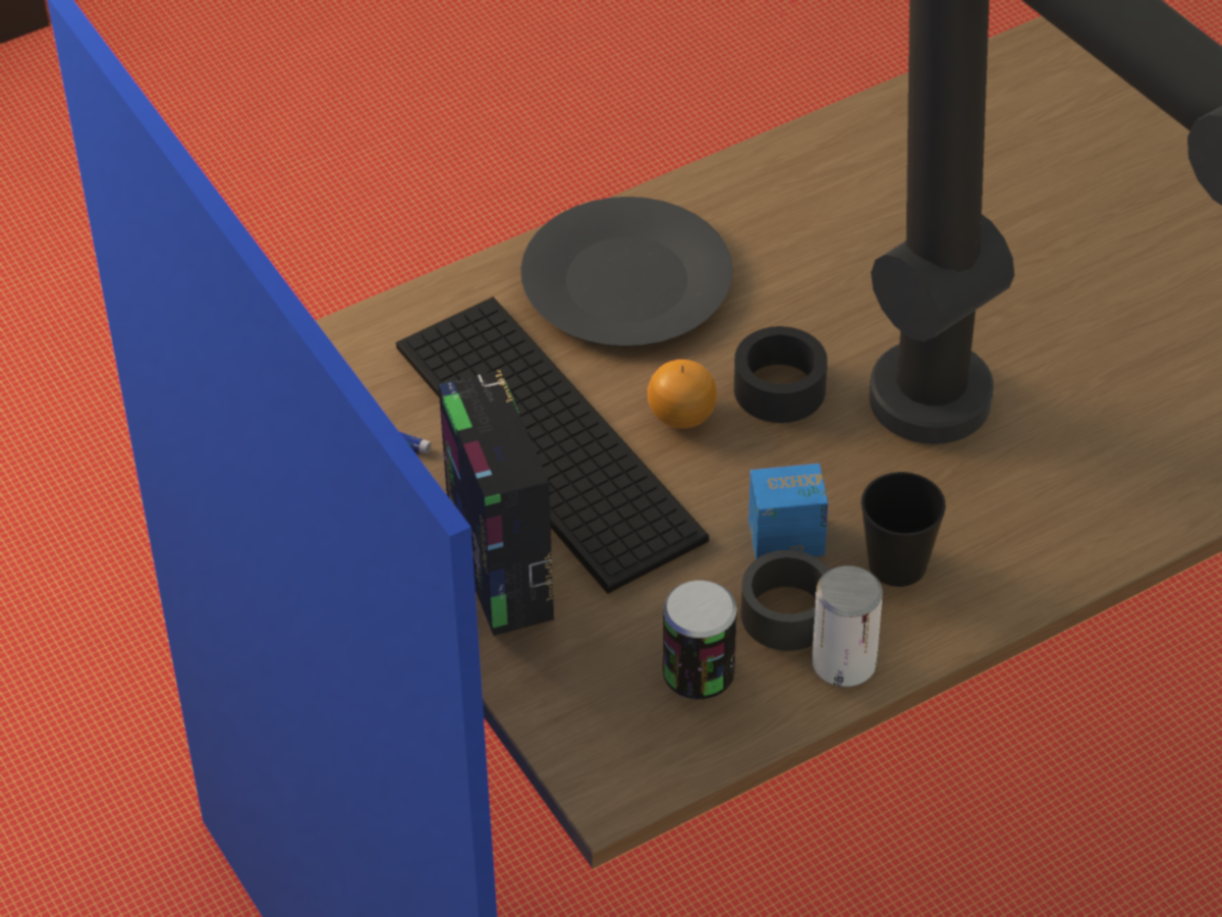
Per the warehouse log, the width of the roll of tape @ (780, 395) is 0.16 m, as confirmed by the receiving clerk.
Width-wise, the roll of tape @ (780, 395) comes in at 0.16 m.
